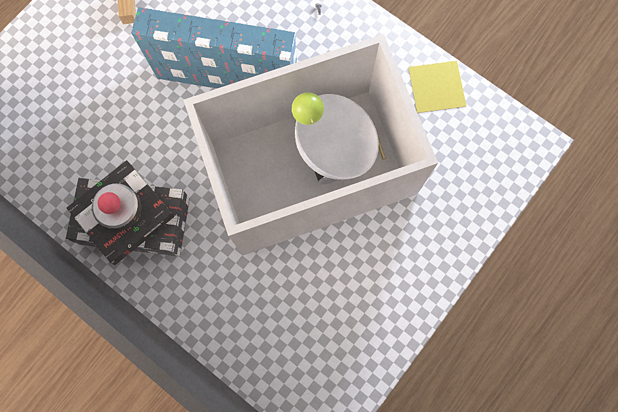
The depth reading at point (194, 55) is 1183 millimeters.
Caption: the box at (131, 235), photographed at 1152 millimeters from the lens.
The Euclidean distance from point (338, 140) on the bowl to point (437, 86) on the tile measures 260 millimeters.
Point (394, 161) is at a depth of 1284 millimeters.
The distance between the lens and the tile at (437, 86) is 1322 millimeters.
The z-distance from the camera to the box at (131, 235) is 1152 millimeters.
